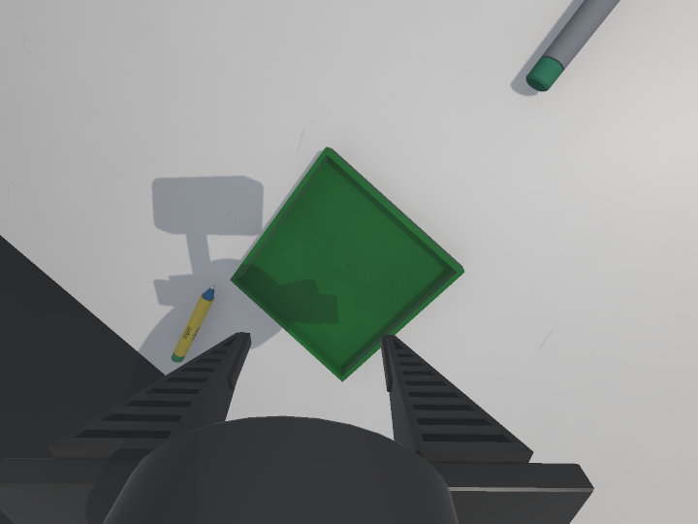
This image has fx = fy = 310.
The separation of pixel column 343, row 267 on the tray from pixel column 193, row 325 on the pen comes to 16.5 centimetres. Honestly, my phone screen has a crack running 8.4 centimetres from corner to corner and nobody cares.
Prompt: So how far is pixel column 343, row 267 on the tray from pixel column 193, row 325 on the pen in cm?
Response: 16.5 centimetres.

